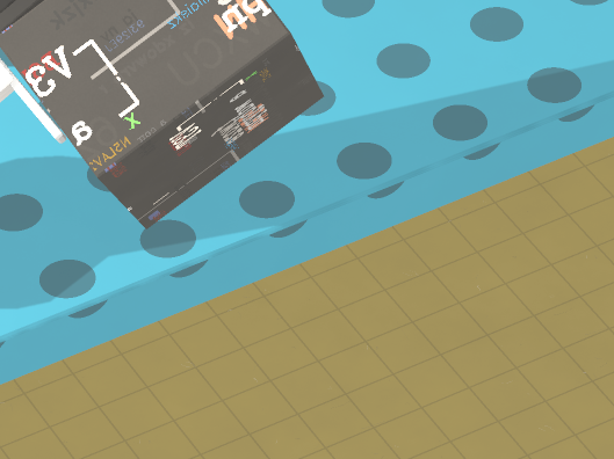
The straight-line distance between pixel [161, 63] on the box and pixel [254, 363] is 152 cm.
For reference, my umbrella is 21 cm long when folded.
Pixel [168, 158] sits 176 cm from the camera.
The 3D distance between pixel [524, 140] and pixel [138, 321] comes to 21 cm.
